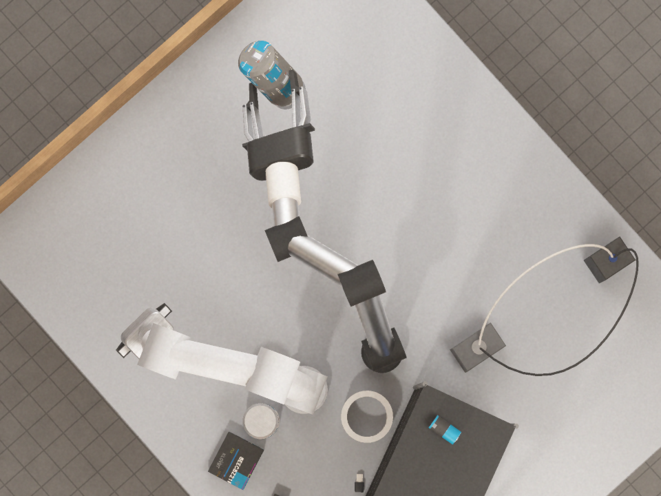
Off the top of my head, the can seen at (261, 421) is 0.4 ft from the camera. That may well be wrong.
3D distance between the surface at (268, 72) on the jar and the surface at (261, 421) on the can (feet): 2.1
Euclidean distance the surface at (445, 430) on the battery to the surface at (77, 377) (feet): 4.8
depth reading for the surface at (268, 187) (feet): 13.2
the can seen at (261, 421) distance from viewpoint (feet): 13.8
